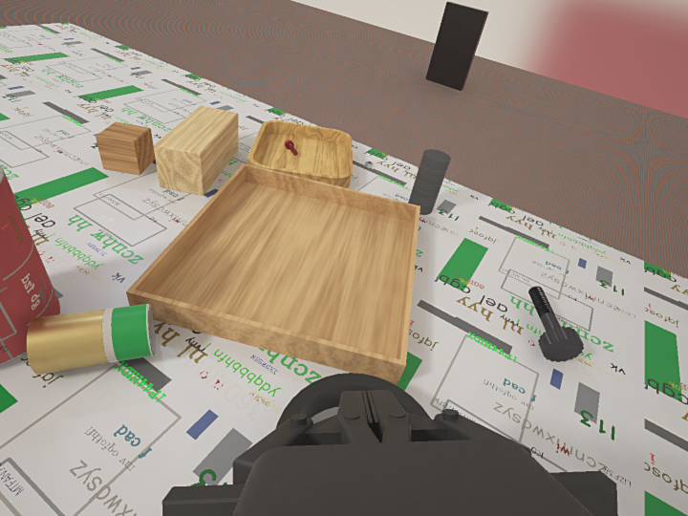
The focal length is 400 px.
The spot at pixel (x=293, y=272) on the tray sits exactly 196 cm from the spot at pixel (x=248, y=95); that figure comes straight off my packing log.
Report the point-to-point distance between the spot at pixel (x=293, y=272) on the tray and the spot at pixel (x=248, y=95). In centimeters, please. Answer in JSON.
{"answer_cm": 196}
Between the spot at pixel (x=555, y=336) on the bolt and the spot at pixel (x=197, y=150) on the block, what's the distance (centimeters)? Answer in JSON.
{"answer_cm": 30}
